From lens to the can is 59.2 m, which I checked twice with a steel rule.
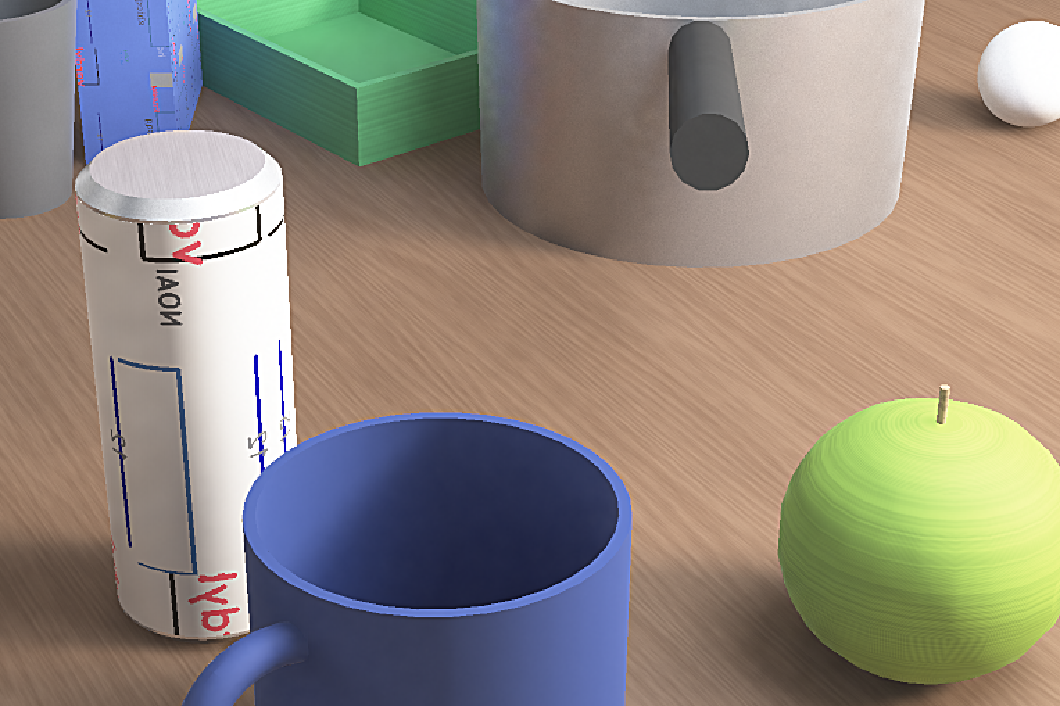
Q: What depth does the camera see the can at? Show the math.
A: 59.2 m can't be right, so I'll go by the picture.
Actual size ≈ 5.2 cm
Edges: (96, 392), (291, 381)
Size in pixels = √((291 − 96)² + (392 − 381)²) = 195 px
Focal length ≈ 2240 px
Depth = focal length × actual size ÷ size in pixels = 2240 × 5.2 ÷ 195 = 59.7 cm
